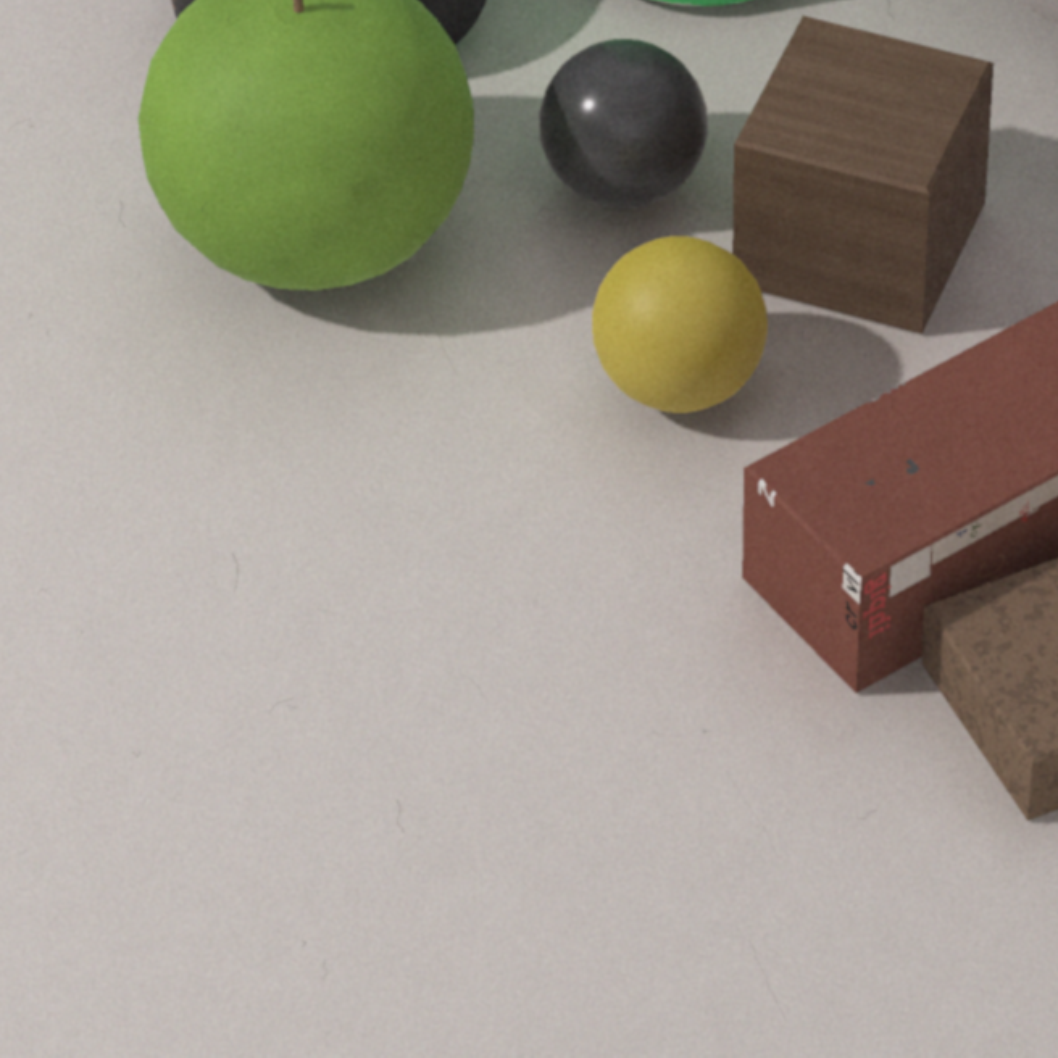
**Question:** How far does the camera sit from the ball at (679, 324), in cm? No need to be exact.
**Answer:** Its depth is about 124 centimetres.

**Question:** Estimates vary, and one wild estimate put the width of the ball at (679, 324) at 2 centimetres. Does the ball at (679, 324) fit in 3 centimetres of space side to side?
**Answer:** no

